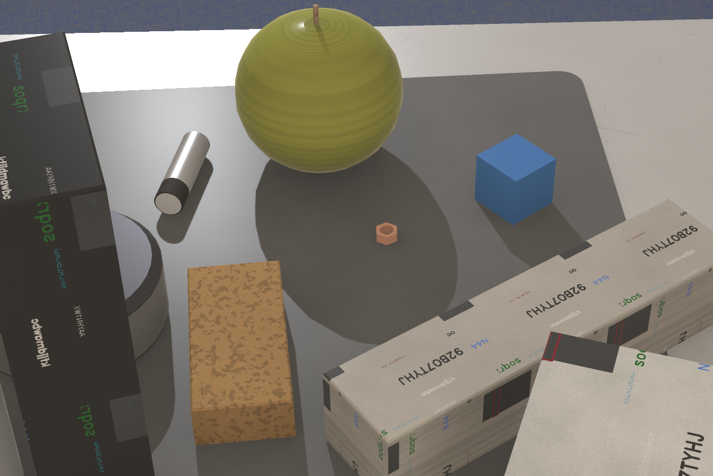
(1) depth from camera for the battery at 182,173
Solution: 68.5 centimetres
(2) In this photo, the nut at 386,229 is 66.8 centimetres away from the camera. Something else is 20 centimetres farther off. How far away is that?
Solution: 86.8 centimetres
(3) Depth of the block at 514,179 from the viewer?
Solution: 65.7 centimetres
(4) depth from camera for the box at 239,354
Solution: 58 centimetres
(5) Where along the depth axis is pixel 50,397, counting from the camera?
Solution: 46.5 centimetres
